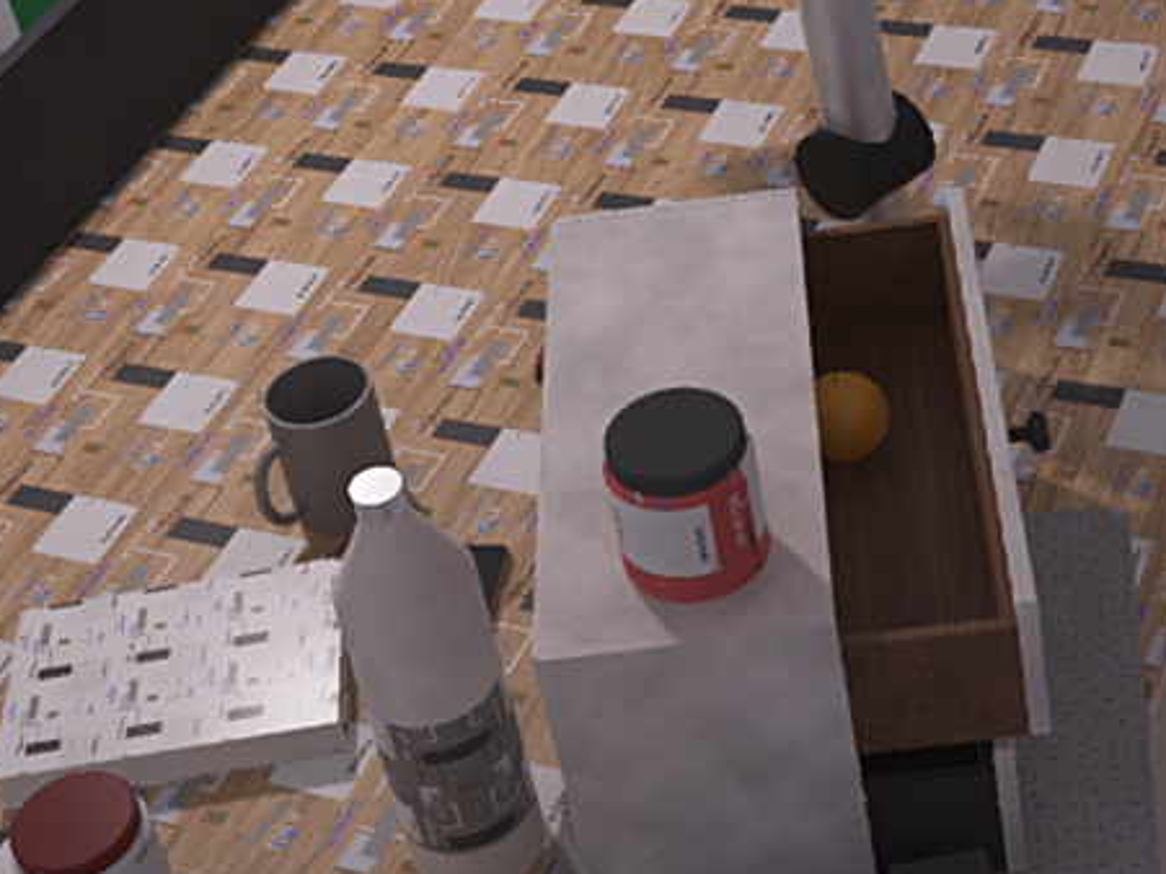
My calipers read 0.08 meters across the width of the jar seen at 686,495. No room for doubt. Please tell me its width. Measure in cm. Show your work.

Physical span ≈ 8.0 cm (from the question)
Answer: 8.0 cm
